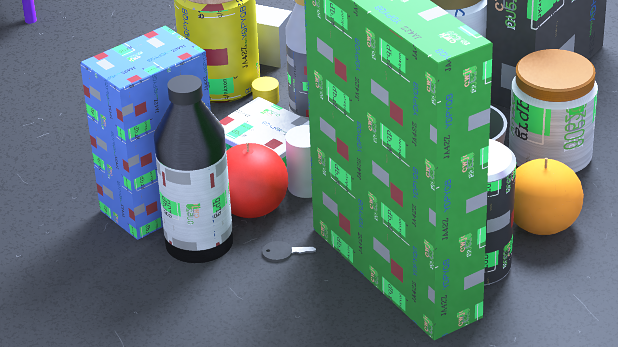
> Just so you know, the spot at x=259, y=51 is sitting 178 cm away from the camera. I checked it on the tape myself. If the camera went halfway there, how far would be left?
89 cm.
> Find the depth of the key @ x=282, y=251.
Roughly 152 cm.
